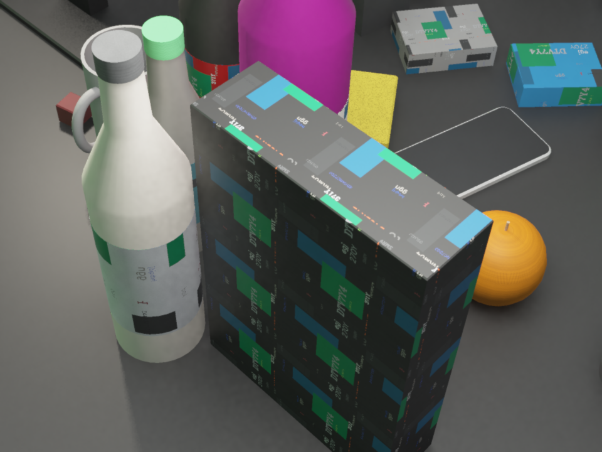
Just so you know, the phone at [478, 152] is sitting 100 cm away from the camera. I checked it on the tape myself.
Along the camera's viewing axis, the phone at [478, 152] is 100 cm out.
